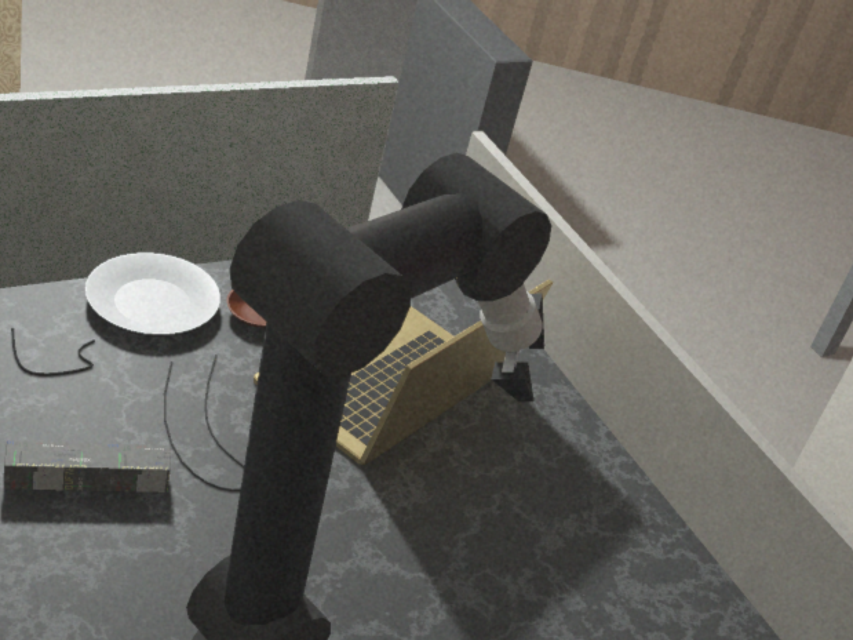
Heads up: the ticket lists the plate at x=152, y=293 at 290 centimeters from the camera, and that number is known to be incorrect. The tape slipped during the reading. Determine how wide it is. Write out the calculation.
Depth ~ 180.4 cm
Edge pixels: (86, 293), (218, 293)
Size in the image = 218 - 86 = 132 px
Focal length ~ 1250 px
Physical size = depth * size in the image / focal length = 180.4 * 132 / 1250 = 19.1 cm
